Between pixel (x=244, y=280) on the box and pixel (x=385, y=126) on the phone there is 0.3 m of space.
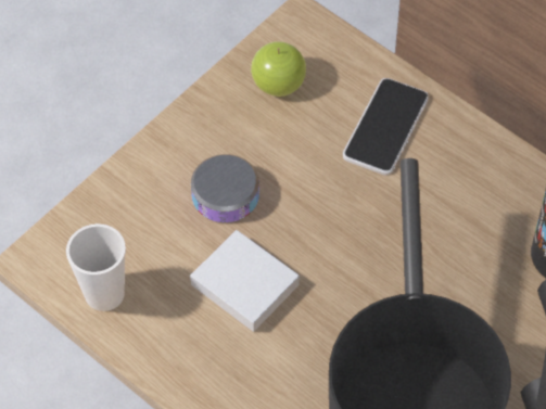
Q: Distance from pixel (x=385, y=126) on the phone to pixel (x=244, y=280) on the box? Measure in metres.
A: 0.3
